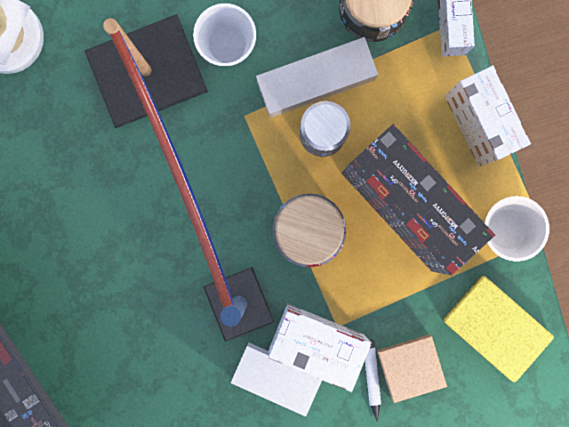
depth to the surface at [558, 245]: 2.48 m
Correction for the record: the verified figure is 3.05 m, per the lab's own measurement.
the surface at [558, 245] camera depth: 3.05 m
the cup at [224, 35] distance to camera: 2.29 m
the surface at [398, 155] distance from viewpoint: 2.01 m
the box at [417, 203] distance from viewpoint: 2.01 m
